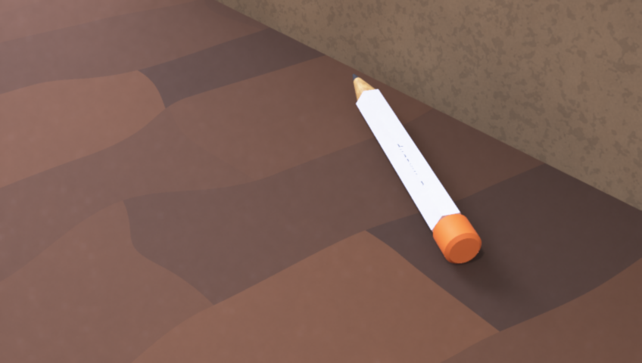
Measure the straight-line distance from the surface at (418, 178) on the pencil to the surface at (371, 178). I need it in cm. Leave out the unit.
2.1
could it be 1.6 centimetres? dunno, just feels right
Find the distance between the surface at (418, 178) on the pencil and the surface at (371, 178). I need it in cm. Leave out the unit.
2.1
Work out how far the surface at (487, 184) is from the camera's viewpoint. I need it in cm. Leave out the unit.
23.2
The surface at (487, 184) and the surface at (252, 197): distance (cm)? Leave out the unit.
7.3
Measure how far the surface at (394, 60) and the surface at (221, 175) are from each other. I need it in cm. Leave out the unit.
8.2
